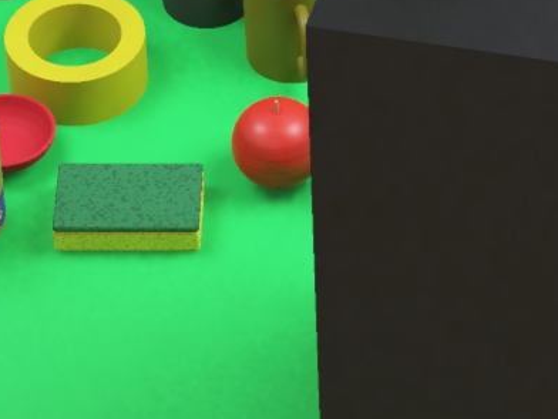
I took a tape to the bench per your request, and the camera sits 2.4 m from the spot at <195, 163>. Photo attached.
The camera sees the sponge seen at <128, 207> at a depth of 2.38 m.
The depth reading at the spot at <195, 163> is 2.4 m.
